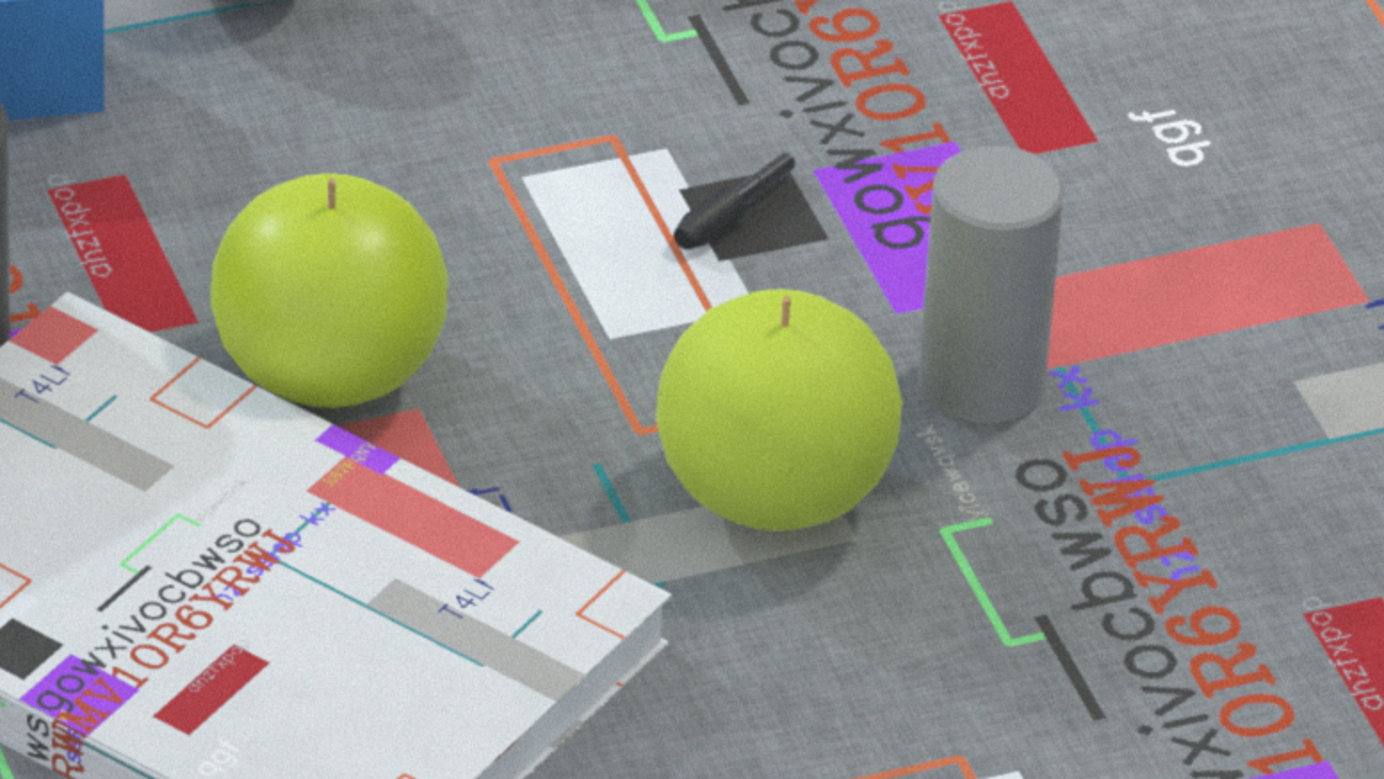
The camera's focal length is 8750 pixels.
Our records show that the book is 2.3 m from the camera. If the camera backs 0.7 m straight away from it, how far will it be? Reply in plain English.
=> It works out to 3 m.
